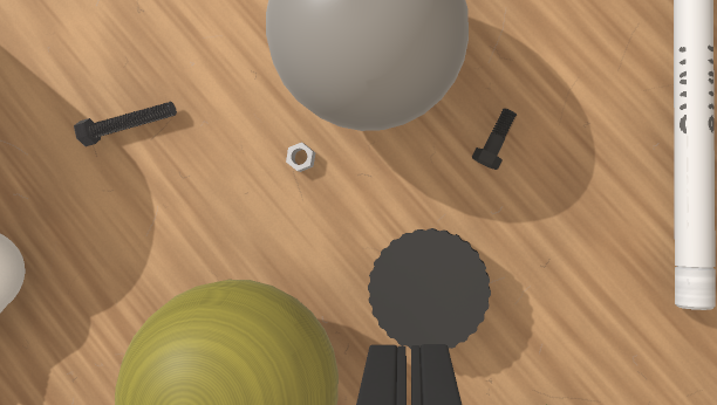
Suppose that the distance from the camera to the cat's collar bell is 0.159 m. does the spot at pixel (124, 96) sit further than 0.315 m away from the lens Nope
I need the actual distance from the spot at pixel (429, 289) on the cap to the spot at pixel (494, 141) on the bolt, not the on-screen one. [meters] 0.059 m
